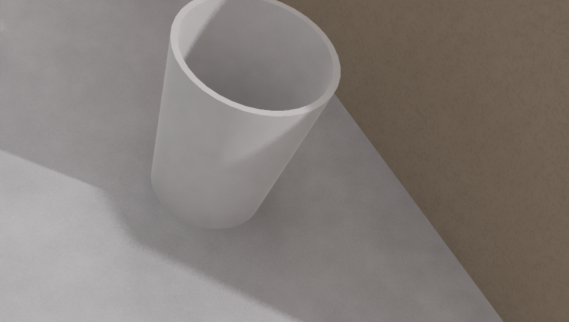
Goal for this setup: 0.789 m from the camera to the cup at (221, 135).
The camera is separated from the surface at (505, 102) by 0.646 m.
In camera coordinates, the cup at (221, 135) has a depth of 0.615 m.
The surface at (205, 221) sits 0.661 m from the camera.
